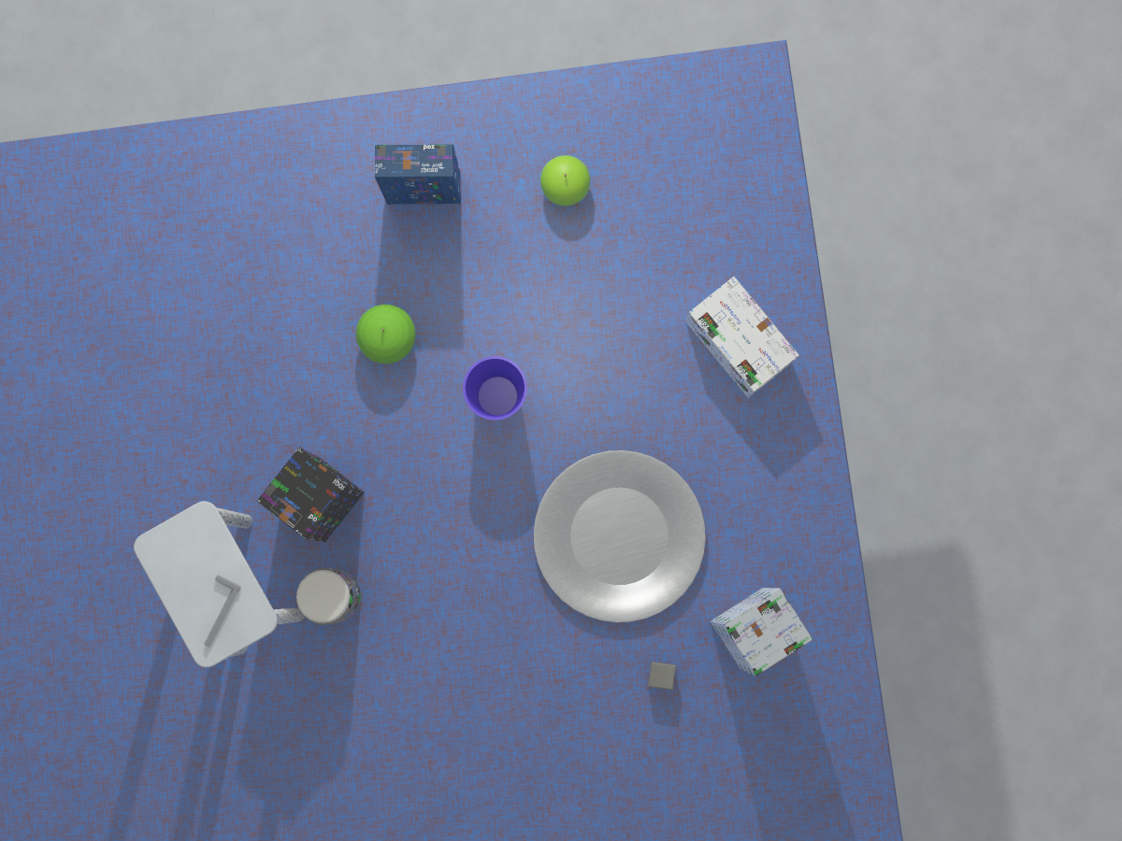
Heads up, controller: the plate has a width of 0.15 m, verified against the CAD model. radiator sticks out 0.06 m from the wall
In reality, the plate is 0.15 m wide.
